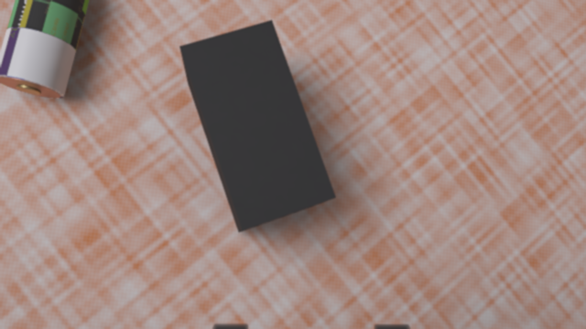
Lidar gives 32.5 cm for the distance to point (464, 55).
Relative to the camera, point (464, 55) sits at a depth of 32.5 cm.
